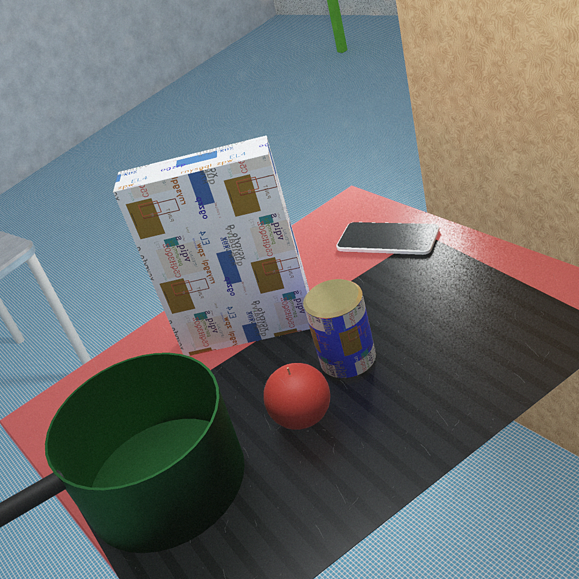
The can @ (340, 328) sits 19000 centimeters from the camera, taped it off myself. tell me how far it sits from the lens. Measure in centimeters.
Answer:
It looks closer to 90.8 centimeters, so I'd double-check that 19000 centimeters.
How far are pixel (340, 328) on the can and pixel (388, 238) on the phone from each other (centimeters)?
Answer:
Approximately 30.8 centimeters.
